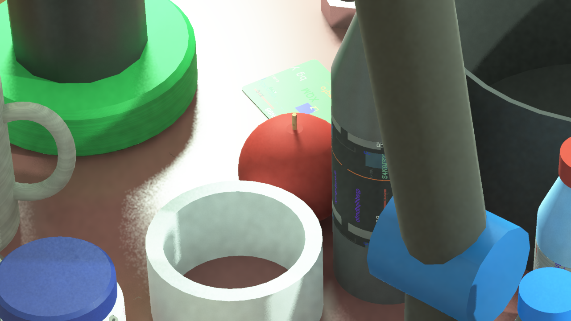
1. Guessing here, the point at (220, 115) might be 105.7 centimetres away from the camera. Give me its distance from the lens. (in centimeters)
130.7 cm
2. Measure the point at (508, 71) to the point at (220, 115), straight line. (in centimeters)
17.7 cm
